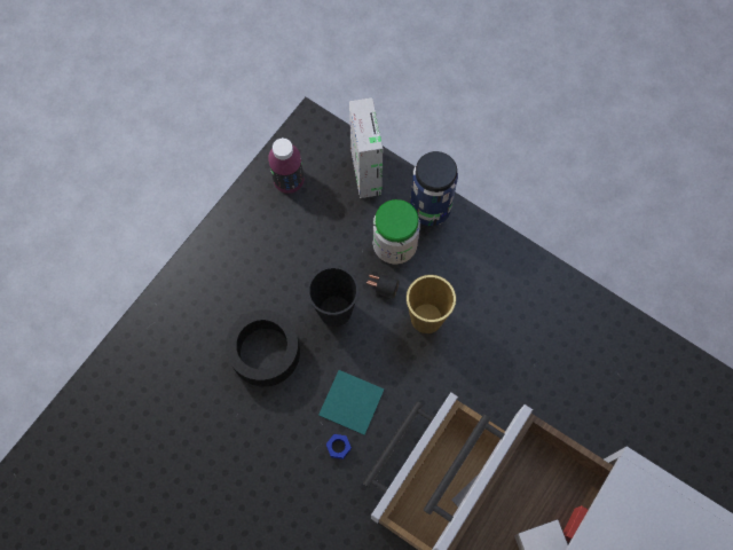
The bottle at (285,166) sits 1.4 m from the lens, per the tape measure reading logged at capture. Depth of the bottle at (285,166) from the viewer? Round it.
That's given as 1.4 m.

